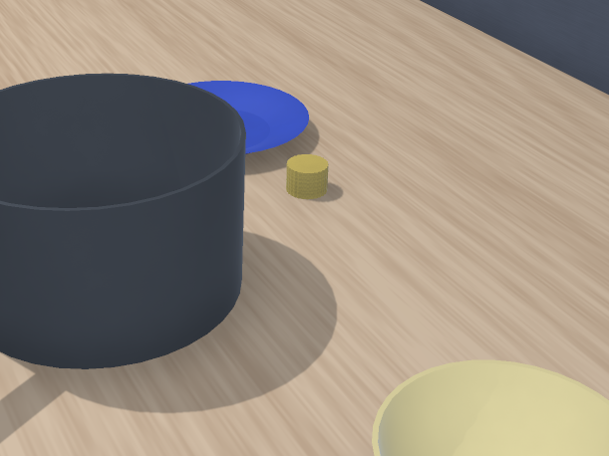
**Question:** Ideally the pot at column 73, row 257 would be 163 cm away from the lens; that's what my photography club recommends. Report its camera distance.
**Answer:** 56.3 cm

